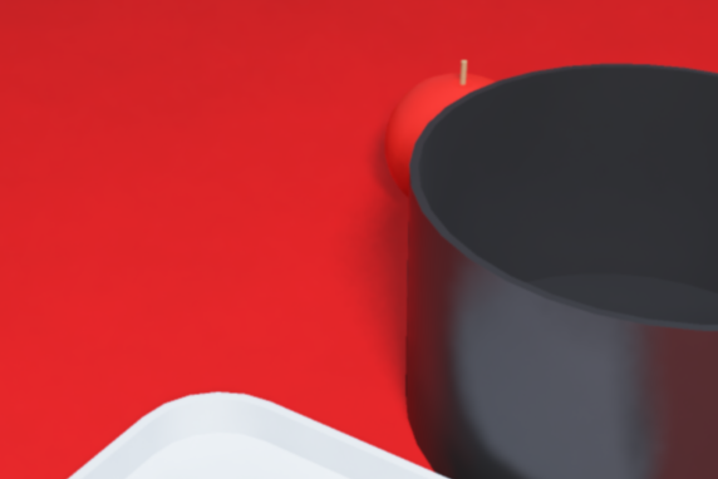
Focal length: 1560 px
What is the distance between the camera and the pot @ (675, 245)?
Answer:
Approx. 61.1 centimeters
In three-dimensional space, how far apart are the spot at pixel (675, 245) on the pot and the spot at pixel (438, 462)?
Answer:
Approx. 15.1 centimeters
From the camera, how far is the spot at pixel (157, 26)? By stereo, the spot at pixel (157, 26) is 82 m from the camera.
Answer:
About 81.7 centimeters, going by the photo. Is 82 m a typo?
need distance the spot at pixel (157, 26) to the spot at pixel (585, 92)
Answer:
Approx. 31 centimeters
